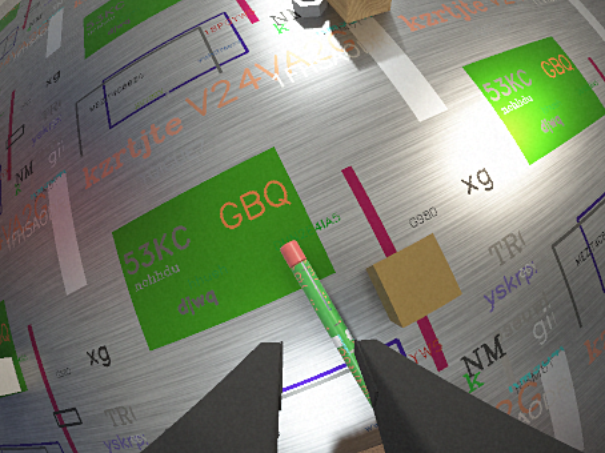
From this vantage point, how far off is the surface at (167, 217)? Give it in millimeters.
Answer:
205 mm
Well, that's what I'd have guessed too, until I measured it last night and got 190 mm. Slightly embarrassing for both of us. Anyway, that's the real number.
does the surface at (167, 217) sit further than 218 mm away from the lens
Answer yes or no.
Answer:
no
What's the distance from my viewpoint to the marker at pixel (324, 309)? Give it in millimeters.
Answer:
162 mm
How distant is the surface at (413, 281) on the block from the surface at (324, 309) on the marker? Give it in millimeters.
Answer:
49 mm
